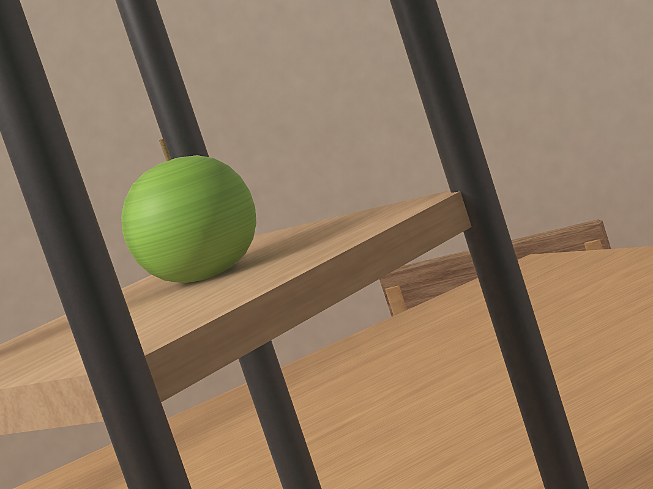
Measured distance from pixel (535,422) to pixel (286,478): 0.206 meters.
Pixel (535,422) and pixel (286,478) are 0.206 meters apart.
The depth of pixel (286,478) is 0.971 meters.
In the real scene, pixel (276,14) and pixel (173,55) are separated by 3.926 meters, point to point.
